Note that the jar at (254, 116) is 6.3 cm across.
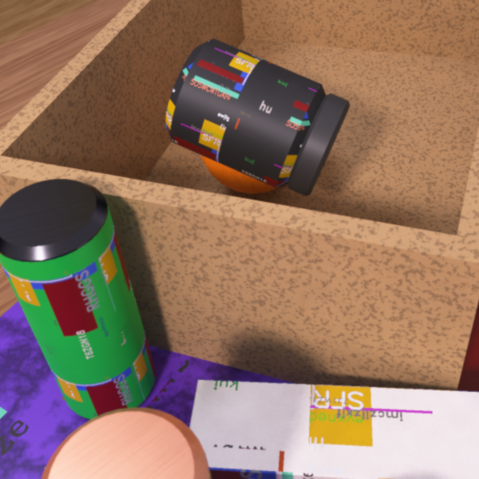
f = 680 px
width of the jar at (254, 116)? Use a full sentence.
The width of the jar at (254, 116) is 6.3 cm.

